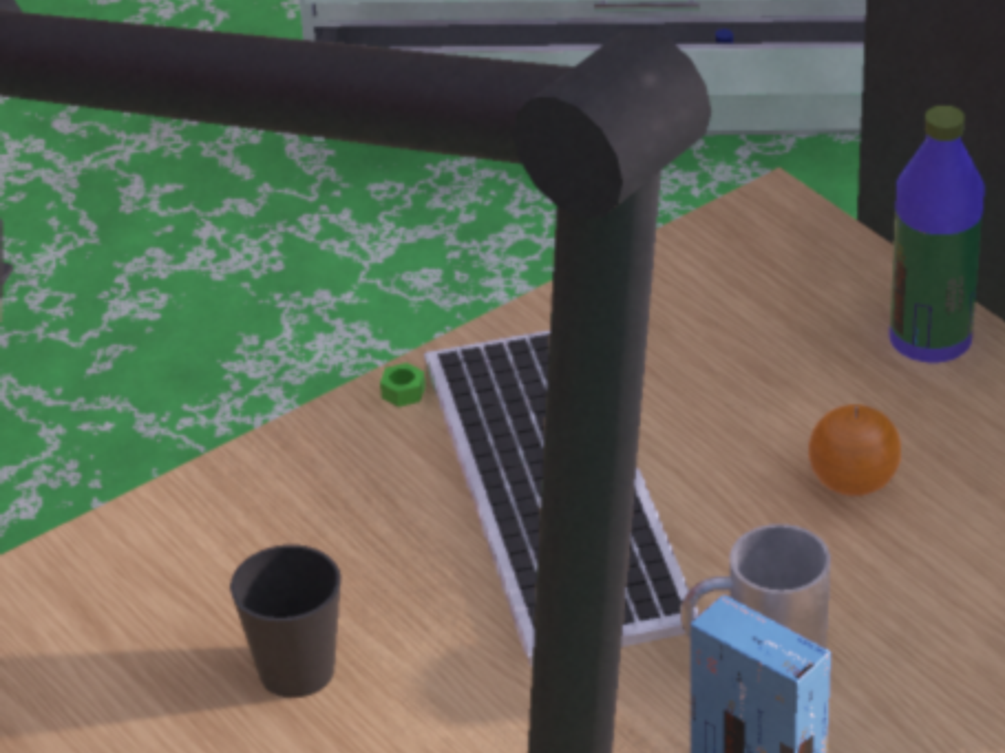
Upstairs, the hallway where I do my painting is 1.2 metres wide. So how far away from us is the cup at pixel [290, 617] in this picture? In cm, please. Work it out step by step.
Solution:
Physical size ≈ 10.7 cm
Edges: (284, 546), (284, 696)
Size in pixels = 696 - 546 = 150 px
Focal length ≈ 2940 px
Distance from the camera = focal length * physical size / size in pixels = 2940 * 10.7 / 150 = 209.7 cm
